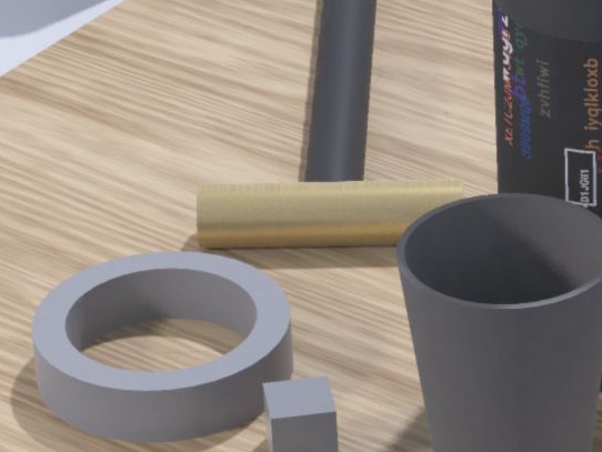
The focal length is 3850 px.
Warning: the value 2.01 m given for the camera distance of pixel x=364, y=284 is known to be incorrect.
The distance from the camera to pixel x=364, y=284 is 1.58 m.
